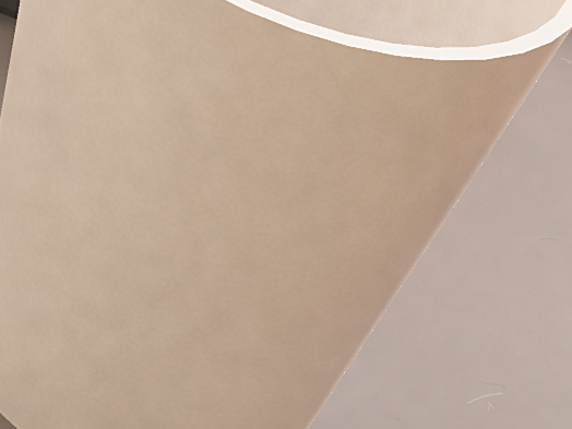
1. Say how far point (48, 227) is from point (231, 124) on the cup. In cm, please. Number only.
4.4
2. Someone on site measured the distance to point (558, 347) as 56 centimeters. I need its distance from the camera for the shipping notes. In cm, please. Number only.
56
